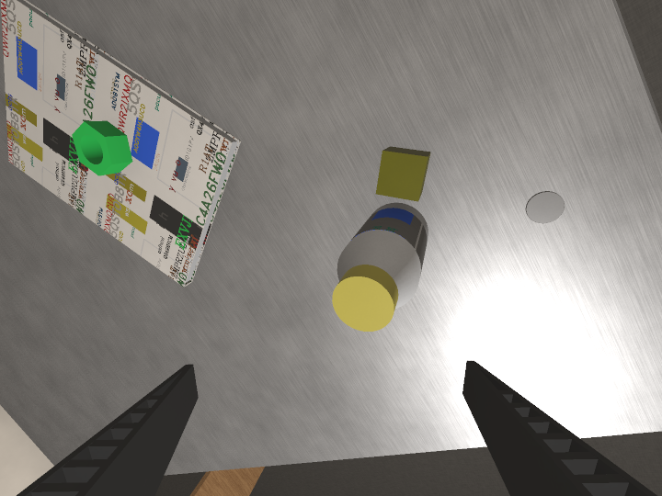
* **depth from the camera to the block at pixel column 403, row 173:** 19.6 cm.
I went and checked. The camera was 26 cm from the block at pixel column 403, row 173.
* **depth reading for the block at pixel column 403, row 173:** 26 cm.
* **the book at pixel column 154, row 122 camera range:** 34.7 cm.
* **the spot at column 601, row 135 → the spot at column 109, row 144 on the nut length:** 46 cm.
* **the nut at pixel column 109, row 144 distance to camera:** 34.9 cm.
